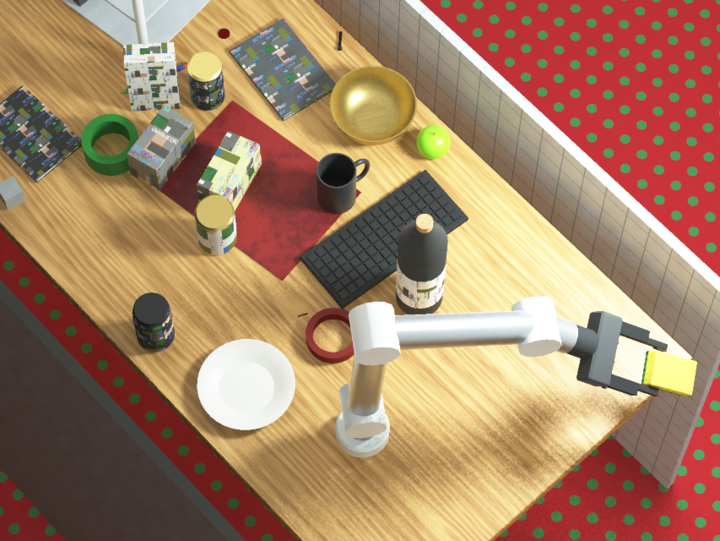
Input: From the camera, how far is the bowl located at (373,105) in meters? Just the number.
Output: 4.44
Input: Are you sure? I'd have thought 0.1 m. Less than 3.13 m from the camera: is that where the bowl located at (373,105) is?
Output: Nope.
